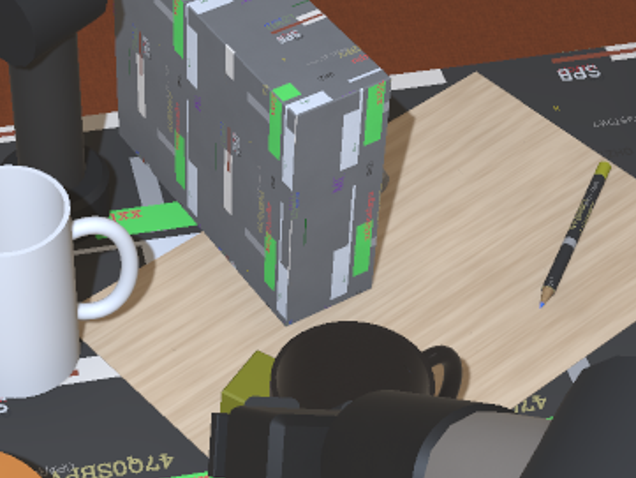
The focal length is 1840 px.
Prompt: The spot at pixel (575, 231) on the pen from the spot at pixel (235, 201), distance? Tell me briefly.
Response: I get 21.7 cm.

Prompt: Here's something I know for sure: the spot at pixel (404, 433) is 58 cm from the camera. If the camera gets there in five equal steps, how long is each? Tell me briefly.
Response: That would be 11.6 cm.

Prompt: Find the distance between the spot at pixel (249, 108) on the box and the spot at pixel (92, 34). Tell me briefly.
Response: Straight line: 126.7 cm.

